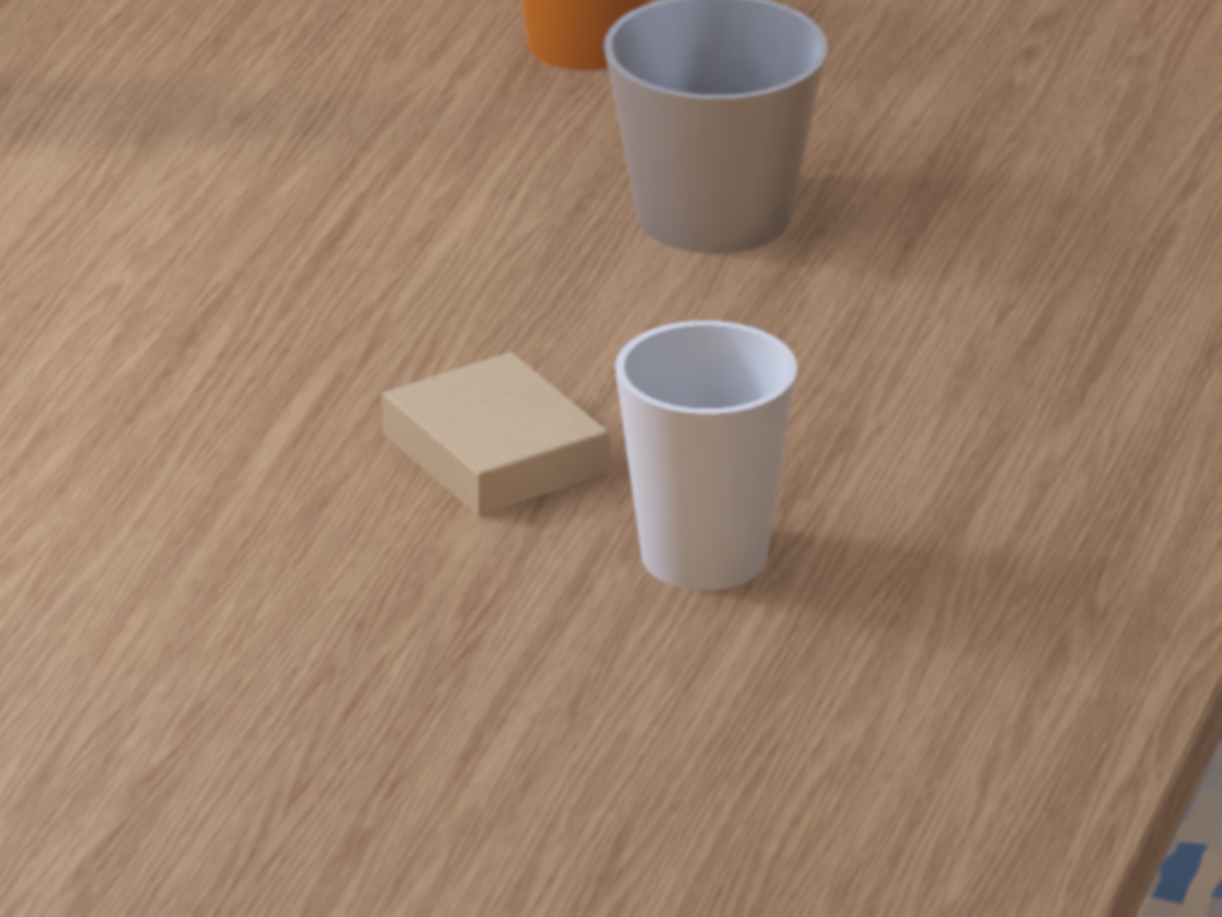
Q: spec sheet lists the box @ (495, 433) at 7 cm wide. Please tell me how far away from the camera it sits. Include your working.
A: Physical size ≈ 7.0 cm (given)
Edges: (413, 460), (578, 407)
Size in the image = √((578 − 413)² + (460 − 407)²) = 173 px
Focal length ≈ 6980 px
Depth = focal length × physical size / size in the image = 6980 × 7.0 / 173 = 282.4 cm
